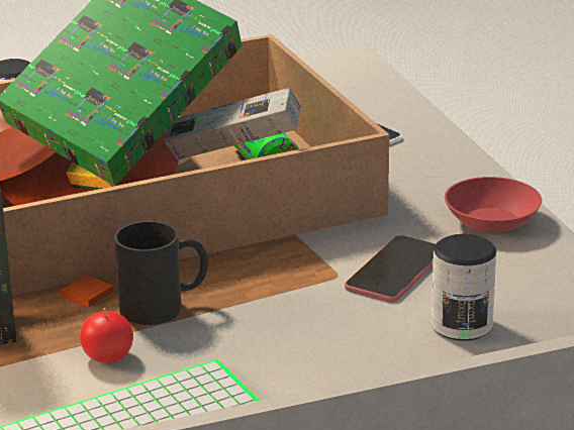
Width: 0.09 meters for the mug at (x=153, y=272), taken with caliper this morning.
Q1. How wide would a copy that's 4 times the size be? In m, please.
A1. 0.36 meters

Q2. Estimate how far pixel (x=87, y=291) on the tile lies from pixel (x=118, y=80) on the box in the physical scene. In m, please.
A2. 0.24 meters

